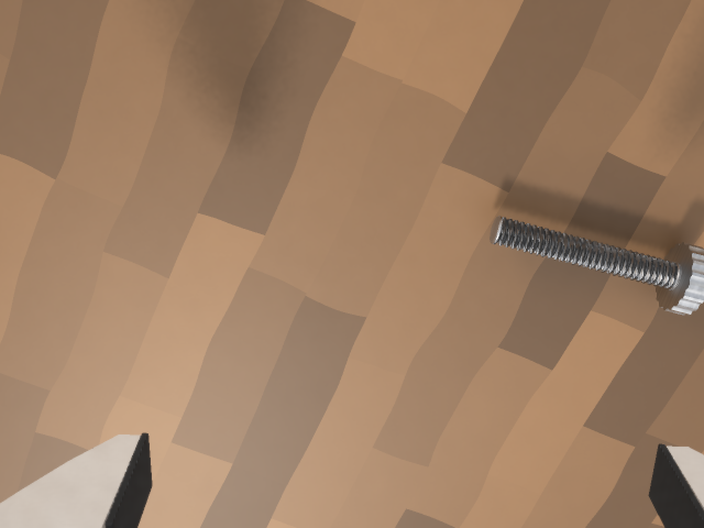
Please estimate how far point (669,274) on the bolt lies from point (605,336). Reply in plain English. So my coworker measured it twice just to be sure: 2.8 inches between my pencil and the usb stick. I'd say 0.9 inches.
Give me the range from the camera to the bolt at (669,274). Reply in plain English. The camera is 6.7 inches from the bolt at (669,274).
